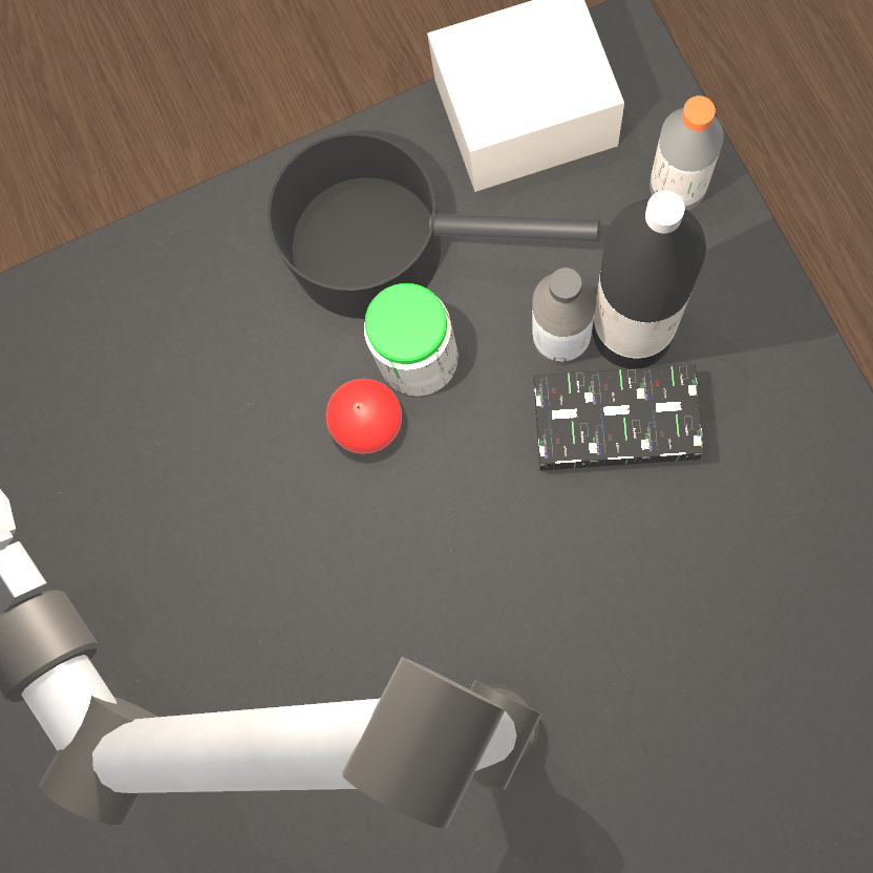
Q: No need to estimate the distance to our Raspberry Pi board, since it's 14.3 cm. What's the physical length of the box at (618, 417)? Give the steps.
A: Distance ≈ 114.4 cm
Endpoints: (536, 423), (699, 411)
Apparent span = √((699 - 536)² + (423 - 411)²) = 163 px
Focal length ≈ 1110 px
Physical span = distance · apparent span / focal length = 114.4 · 163 / 1110 = 16.8 cm
